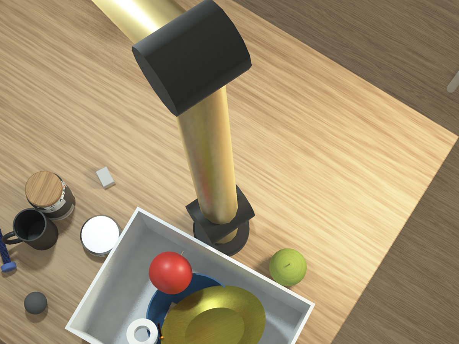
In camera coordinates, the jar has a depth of 4.9 feet.
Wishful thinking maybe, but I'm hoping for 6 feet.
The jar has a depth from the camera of 4.9 feet.
